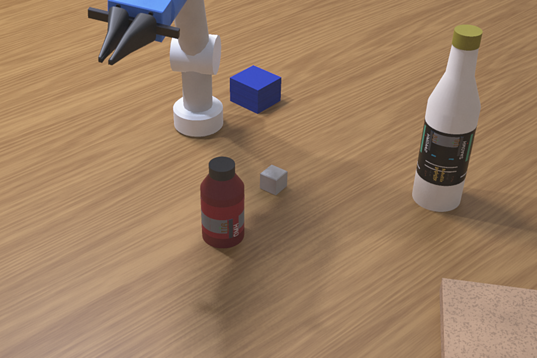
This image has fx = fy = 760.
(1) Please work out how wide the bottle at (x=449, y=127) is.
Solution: Probably around 5.8 centimetres.
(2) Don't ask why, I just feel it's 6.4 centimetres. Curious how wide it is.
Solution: My estimate is 5.8 centimetres.
